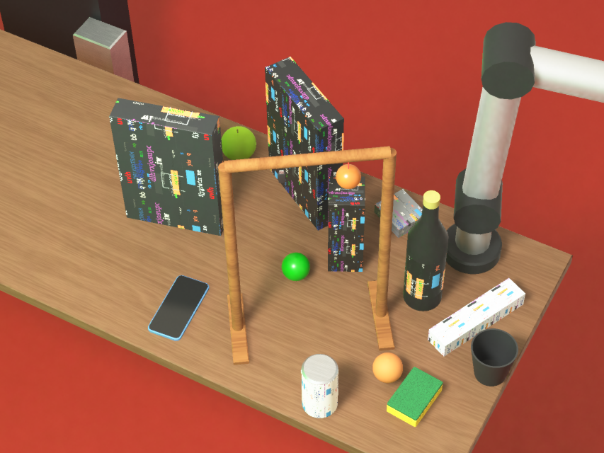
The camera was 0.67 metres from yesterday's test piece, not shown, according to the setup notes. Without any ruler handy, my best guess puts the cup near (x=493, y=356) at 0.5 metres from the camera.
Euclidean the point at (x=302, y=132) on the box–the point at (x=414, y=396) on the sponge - 0.55 metres.
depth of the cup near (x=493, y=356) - 2.61 metres.
